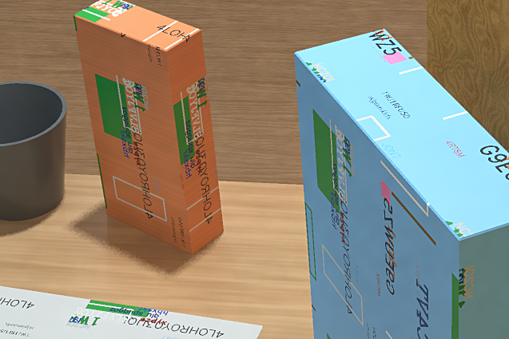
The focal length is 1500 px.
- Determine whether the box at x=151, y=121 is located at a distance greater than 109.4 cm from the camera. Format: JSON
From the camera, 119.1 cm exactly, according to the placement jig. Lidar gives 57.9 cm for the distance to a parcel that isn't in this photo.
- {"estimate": true}
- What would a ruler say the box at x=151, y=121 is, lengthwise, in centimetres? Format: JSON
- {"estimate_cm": 20.6}
